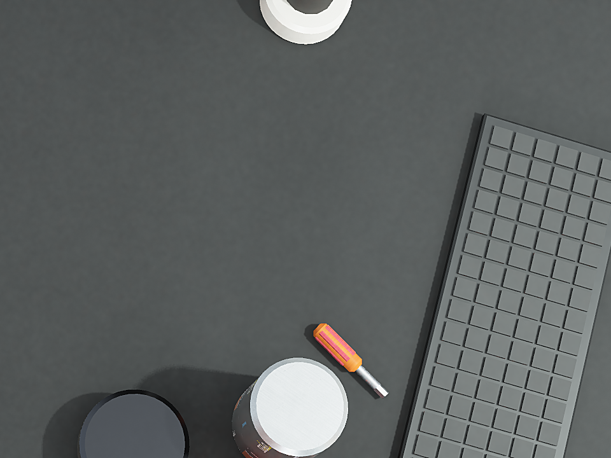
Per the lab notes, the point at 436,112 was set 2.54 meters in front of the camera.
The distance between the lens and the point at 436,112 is 2.54 meters.
